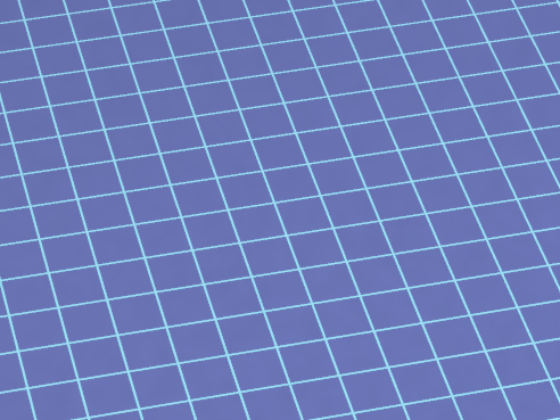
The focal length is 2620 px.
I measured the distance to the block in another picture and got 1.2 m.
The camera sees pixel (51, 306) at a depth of 1.7 m.
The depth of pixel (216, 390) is 1.6 m.
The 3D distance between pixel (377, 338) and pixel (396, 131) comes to 0.2 m.
